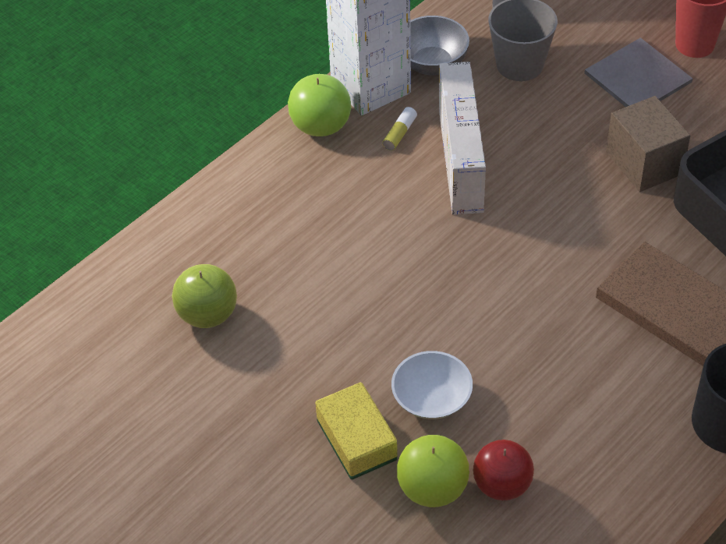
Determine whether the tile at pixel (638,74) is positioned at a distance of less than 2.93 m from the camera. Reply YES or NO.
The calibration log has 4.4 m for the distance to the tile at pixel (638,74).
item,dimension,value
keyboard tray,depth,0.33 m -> NO
